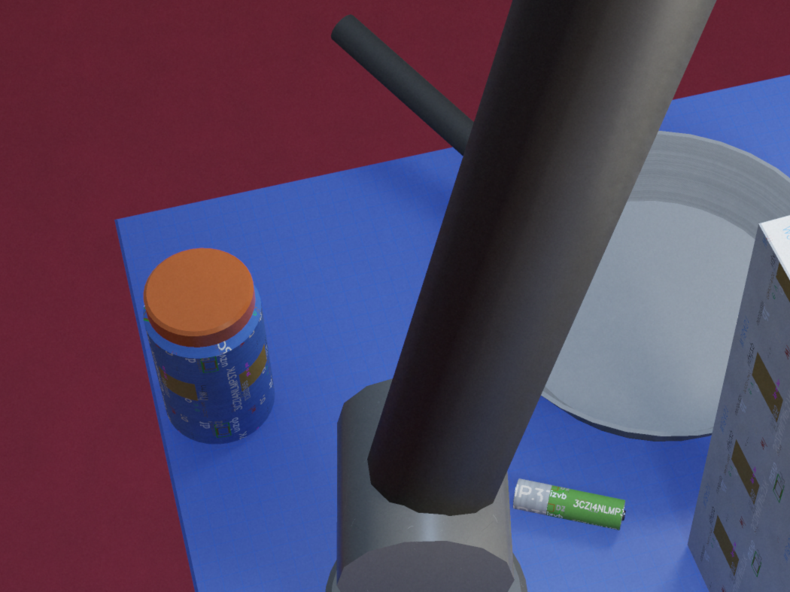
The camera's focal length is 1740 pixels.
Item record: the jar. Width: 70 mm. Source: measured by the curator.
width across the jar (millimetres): 70
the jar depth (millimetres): 1051
